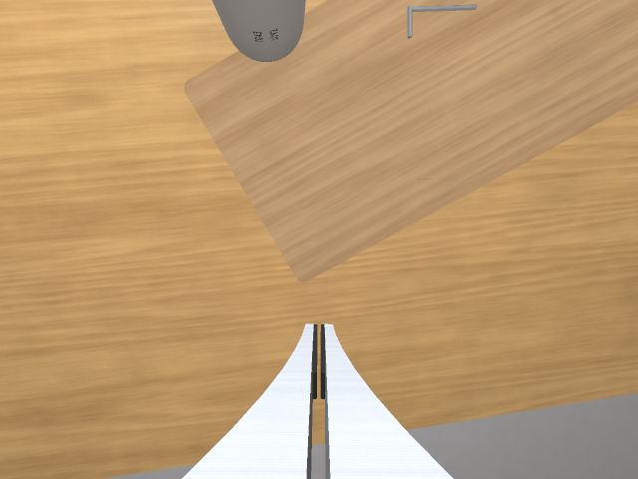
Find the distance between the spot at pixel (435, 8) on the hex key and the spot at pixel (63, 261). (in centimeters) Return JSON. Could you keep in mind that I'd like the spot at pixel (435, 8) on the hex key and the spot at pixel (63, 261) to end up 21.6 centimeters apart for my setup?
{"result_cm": 40.5}
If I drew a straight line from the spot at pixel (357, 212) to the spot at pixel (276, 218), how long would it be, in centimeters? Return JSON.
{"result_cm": 8}
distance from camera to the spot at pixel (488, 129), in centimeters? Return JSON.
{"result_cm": 27.3}
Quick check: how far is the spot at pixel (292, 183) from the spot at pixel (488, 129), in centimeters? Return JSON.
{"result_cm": 19.8}
